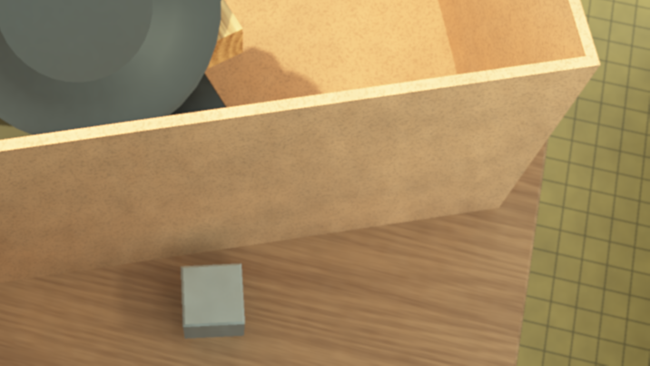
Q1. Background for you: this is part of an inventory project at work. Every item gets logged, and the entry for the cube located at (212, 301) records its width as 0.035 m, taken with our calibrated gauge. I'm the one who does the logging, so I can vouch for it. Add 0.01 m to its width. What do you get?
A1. 0.045 m

